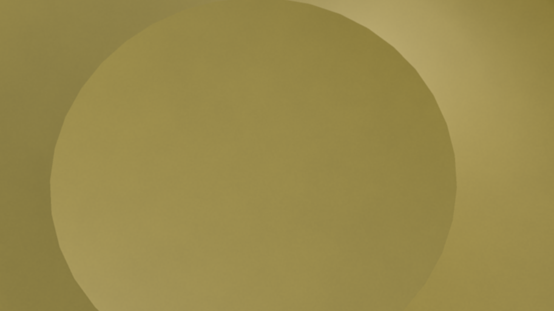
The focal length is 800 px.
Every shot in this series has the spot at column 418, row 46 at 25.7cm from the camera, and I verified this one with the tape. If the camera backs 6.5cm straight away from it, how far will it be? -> 32.2cm
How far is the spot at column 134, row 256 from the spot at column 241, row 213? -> 3.3cm
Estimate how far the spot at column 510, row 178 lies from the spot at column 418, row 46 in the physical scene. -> 5.3cm
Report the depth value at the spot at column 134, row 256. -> 23.3cm
